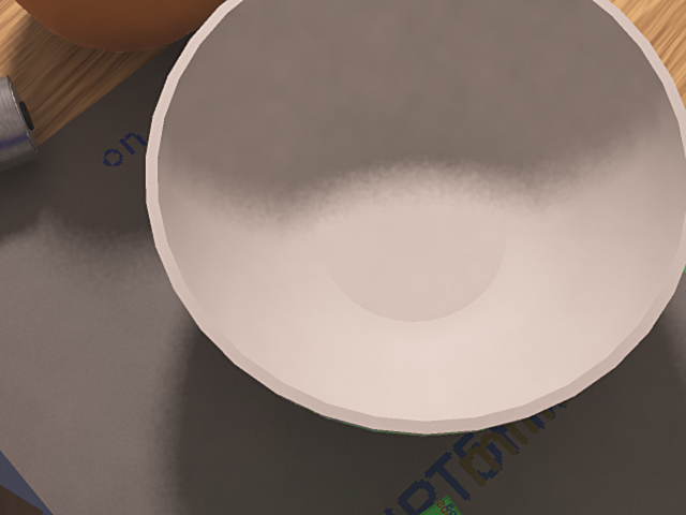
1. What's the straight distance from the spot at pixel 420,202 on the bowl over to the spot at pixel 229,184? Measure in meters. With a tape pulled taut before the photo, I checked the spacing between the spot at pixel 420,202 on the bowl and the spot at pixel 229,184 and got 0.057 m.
0.057 m
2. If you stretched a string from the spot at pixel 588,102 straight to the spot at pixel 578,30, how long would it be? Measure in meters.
0.021 m
